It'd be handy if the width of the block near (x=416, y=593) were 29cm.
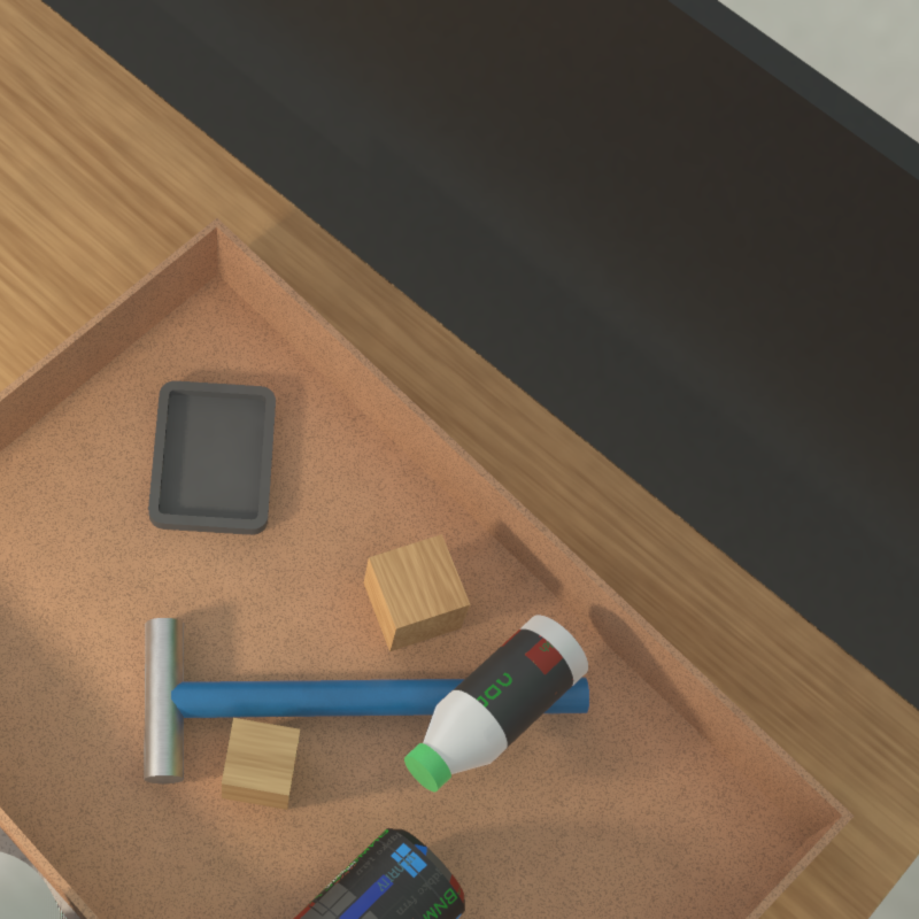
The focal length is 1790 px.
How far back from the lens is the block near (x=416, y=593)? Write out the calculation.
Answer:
Real size ≈ 6.1 cm
Edges: (374, 606), (459, 578)
Size in pixels = sqrt((459 - 374)^2 + (606 - 578)^2) = 89 px
Distance from the camera = focal length * real size / size in pixels = 1790 * 6.1 / 89 = 122.7 cm
